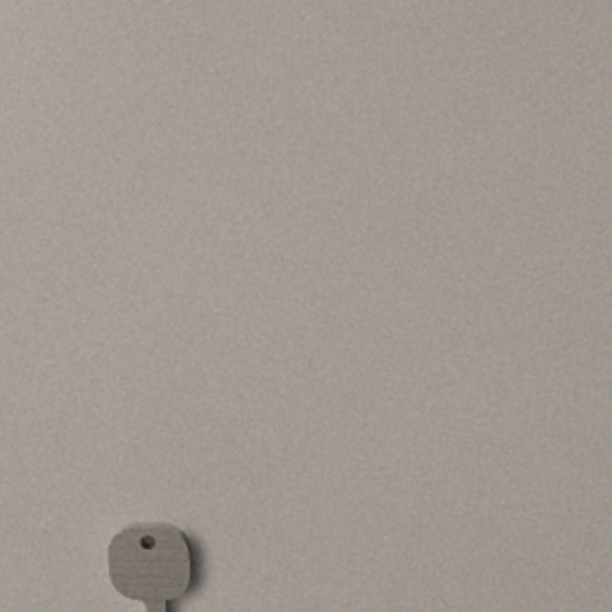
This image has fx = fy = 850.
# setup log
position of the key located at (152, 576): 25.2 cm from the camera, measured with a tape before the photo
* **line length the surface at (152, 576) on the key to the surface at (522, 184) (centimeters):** 15.8
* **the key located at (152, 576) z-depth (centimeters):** 25.2
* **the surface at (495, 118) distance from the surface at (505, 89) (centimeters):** 0.7
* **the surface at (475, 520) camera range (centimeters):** 25.1
